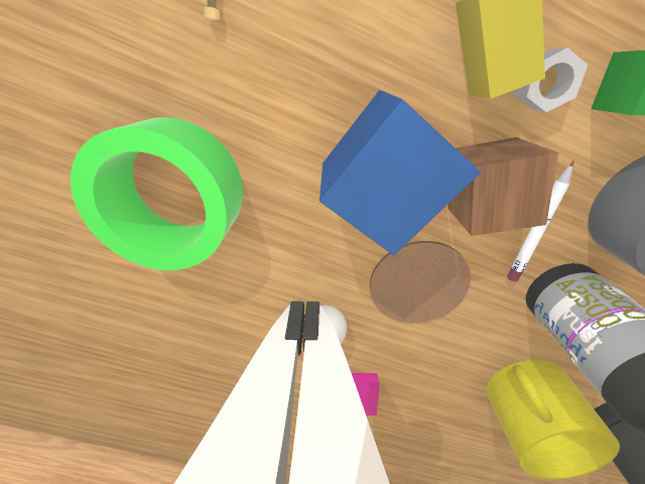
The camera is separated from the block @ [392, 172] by 16 centimeters.
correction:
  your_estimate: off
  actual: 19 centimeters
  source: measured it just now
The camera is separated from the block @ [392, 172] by 19 centimeters.
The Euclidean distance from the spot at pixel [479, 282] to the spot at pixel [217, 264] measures 29 centimeters.
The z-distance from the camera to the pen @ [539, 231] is 30 centimeters.
